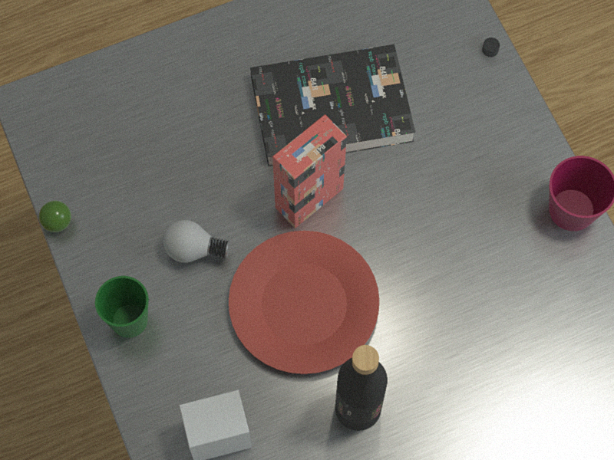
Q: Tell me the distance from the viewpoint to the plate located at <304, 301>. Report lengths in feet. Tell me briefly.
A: Approximately 5.8 ft.
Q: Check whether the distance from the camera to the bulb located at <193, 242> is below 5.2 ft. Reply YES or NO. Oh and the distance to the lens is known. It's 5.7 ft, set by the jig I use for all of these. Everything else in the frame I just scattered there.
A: NO
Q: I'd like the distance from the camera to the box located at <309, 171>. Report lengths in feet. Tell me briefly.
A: That's 5.5 ft.
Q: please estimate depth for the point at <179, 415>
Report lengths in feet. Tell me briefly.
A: 5.6 ft.
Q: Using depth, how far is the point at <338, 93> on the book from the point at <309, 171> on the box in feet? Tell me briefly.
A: It comes to 0.7 ft.
